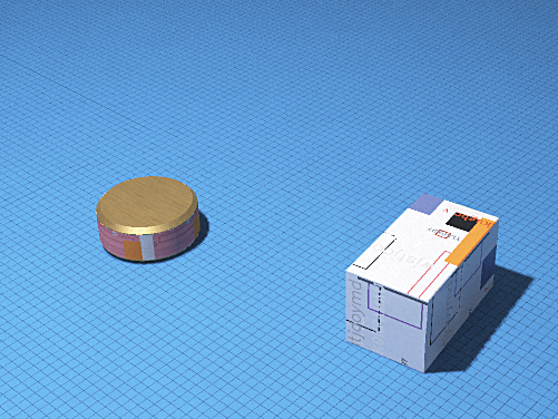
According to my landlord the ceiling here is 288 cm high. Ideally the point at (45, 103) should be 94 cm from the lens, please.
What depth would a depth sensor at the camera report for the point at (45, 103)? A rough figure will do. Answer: 112 cm
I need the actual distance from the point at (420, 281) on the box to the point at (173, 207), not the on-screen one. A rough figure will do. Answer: 24 cm
